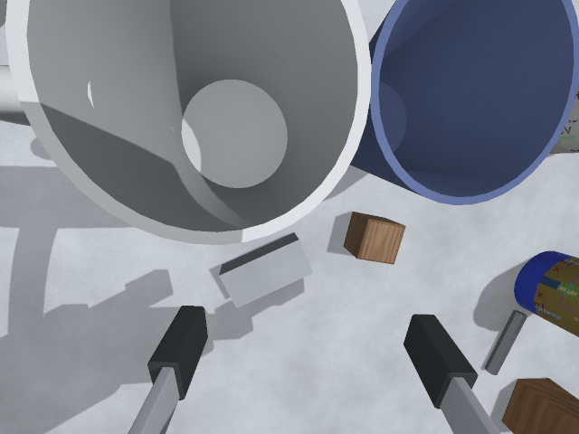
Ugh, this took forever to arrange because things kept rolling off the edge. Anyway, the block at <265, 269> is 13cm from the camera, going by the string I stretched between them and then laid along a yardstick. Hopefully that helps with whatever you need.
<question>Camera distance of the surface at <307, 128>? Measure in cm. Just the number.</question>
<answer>8.4</answer>
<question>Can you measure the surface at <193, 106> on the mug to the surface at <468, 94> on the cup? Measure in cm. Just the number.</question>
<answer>12.4</answer>
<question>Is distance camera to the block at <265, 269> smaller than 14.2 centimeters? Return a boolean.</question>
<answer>True</answer>
